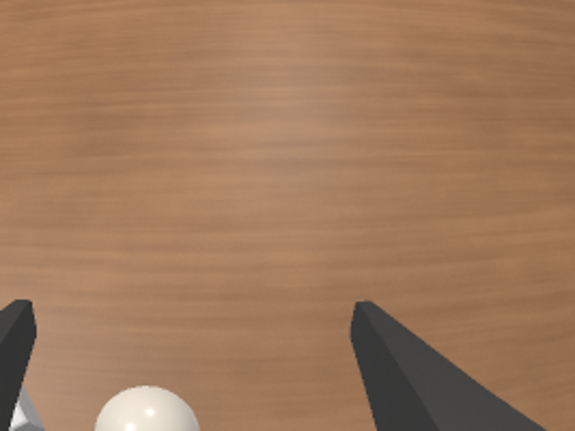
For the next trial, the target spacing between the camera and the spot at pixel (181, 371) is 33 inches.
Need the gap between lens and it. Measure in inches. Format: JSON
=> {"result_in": 6.5}
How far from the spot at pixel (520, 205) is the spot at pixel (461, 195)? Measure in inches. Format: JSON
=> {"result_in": 1.1}
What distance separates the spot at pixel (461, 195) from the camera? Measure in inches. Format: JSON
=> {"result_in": 8.3}
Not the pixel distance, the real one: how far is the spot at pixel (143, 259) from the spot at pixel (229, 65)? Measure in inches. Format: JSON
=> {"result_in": 4.3}
